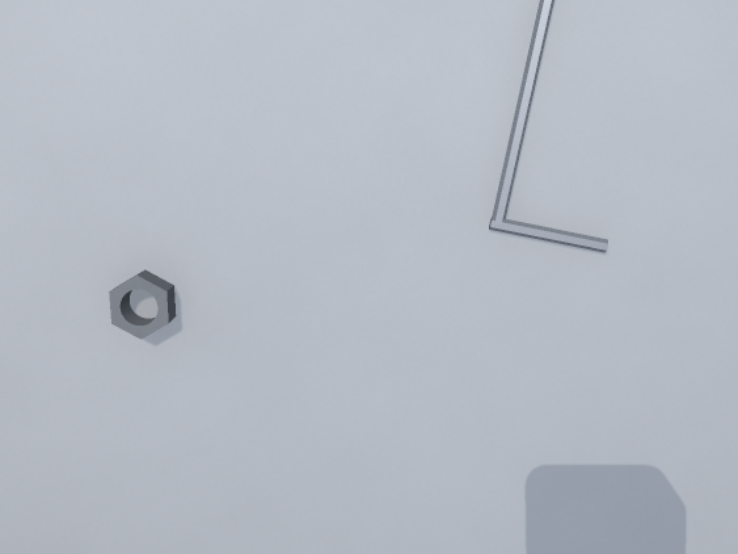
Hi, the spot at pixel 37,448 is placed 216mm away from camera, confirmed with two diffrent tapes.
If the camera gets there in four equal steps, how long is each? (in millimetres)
It works out to 54mm.

